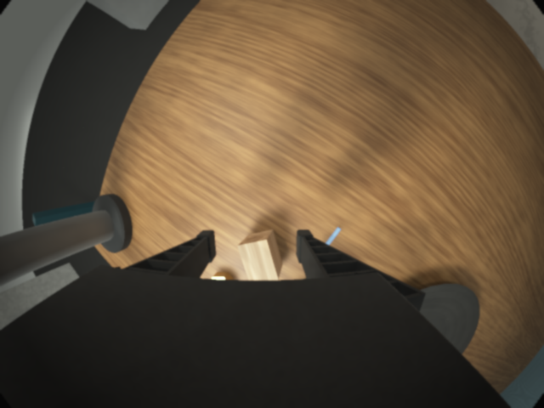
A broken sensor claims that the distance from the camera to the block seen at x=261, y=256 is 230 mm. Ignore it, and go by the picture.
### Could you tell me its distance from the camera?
Approximately 181 mm

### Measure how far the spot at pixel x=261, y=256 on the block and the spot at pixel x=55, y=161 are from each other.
Approximately 2807 mm

